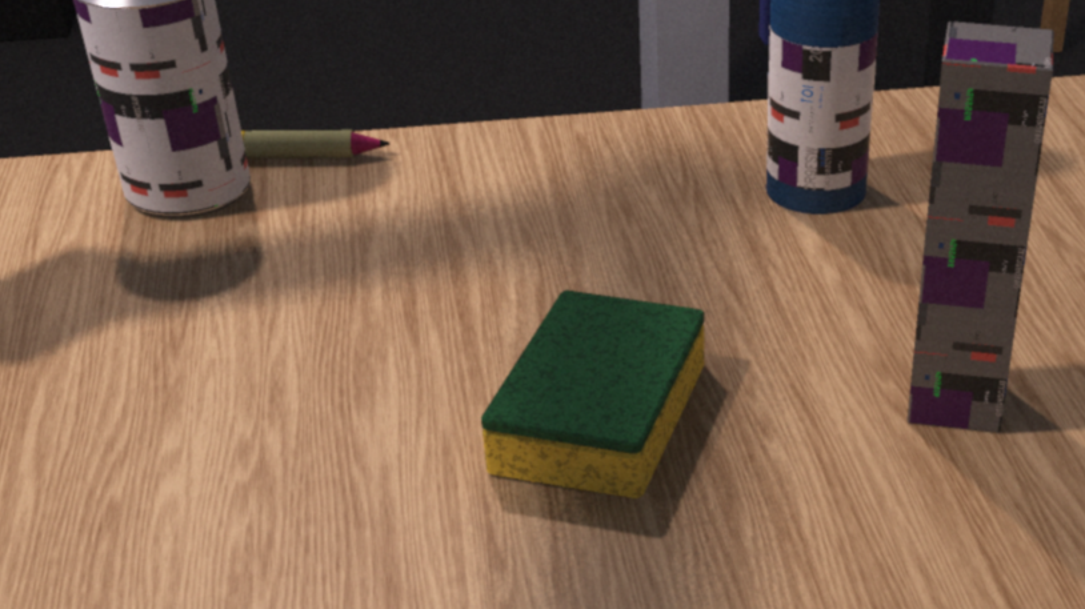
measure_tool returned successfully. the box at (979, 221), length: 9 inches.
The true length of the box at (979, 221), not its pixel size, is 9 inches.
